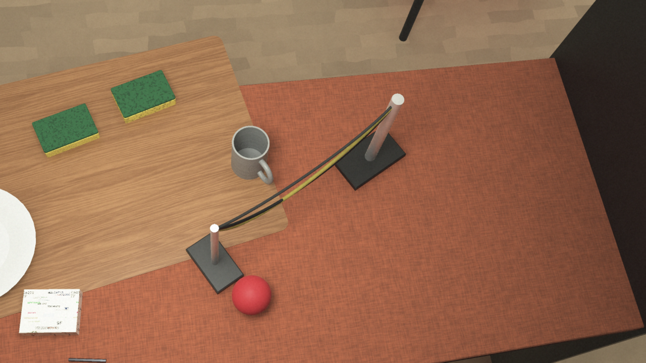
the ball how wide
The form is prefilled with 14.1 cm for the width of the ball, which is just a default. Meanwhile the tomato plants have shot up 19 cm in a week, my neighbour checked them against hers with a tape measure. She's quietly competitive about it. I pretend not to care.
The ball: about 6.5 cm.
